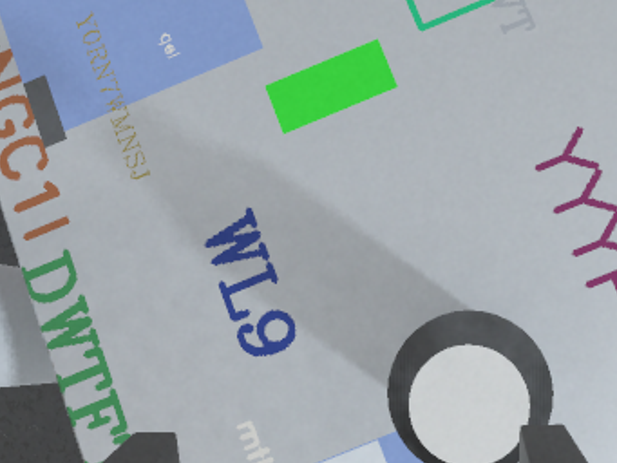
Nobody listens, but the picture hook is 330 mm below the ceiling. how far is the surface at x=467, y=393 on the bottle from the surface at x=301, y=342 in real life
176 mm
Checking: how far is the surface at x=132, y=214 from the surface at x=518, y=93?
198 mm
